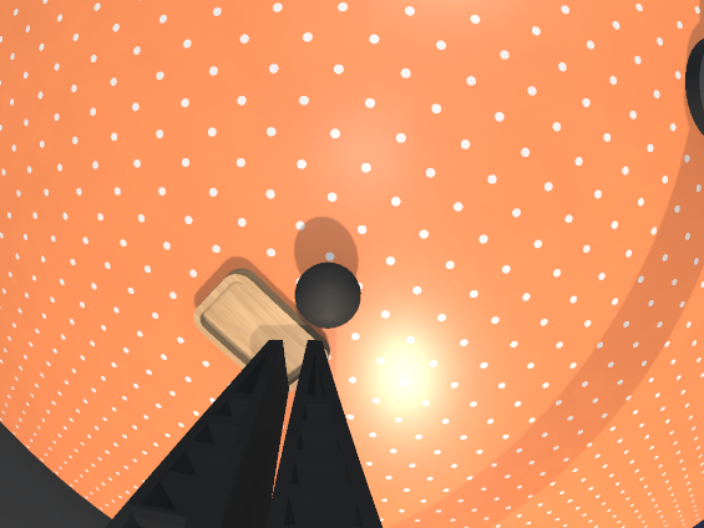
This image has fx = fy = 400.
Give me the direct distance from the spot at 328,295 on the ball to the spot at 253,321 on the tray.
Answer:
about 8.4cm
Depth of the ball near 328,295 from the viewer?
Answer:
about 23.5cm
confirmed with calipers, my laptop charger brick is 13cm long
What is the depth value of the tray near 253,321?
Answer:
about 28.9cm
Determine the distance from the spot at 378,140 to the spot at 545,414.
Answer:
about 27.4cm
